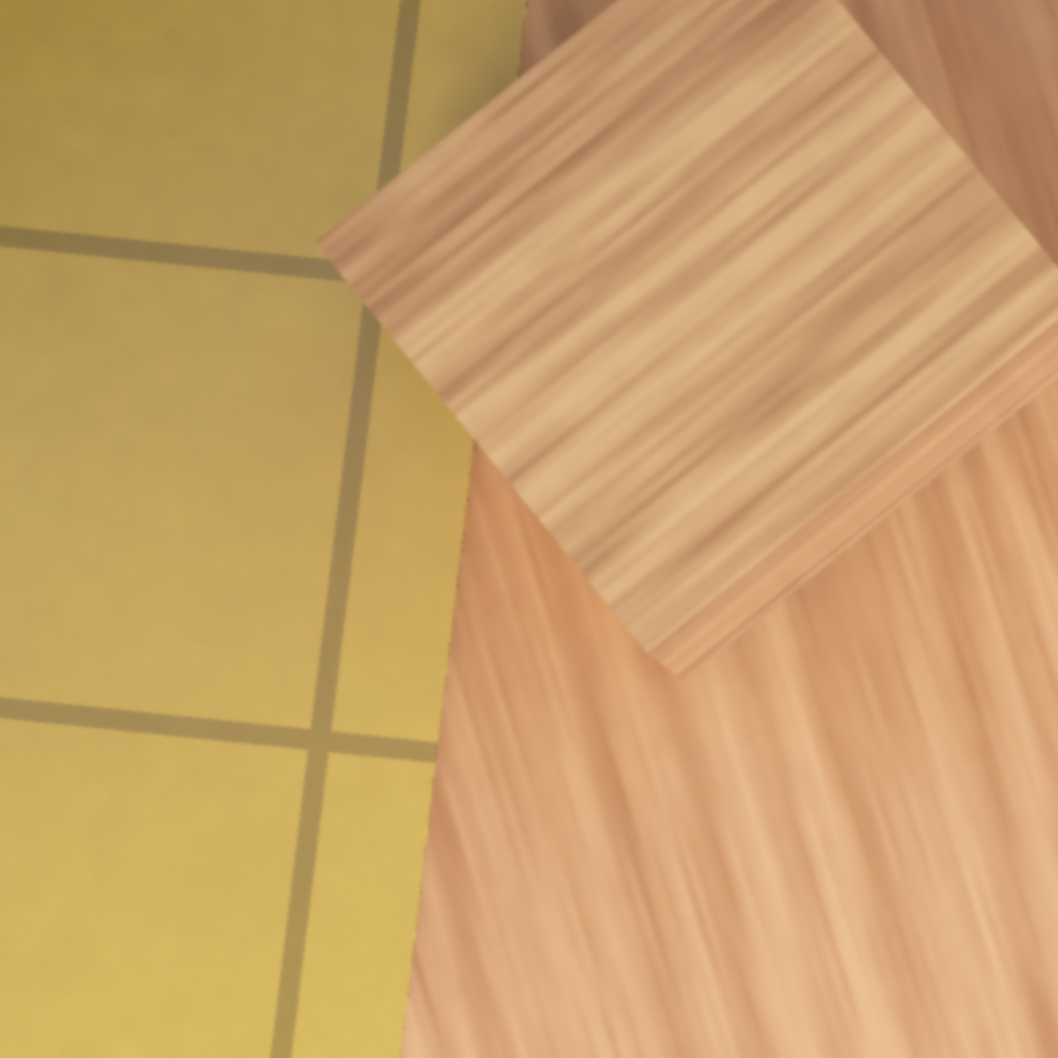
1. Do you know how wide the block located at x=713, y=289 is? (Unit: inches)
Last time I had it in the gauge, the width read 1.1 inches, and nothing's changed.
The stated value is 1.1 inches.
